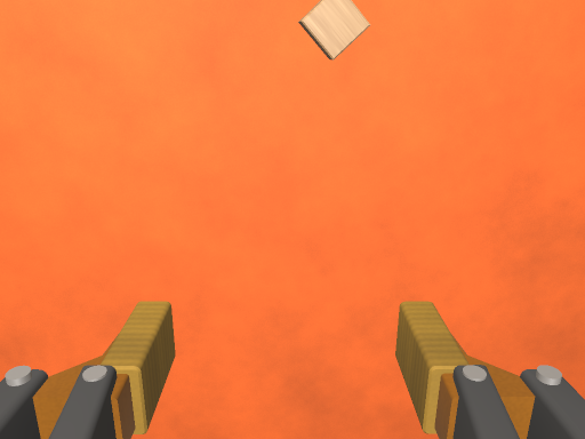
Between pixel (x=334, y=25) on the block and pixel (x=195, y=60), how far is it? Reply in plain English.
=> Around 9.2 cm, point to point.
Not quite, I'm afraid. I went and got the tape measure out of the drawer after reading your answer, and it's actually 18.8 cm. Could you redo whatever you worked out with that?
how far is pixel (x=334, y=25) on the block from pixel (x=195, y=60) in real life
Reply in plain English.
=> According to the information above, 18.8 cm.
